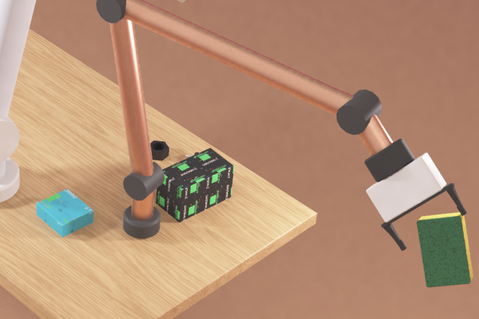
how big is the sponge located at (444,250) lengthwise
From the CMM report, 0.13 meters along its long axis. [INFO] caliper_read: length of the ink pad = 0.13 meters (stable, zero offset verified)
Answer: 0.13 meters
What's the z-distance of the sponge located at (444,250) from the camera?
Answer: 2.3 meters
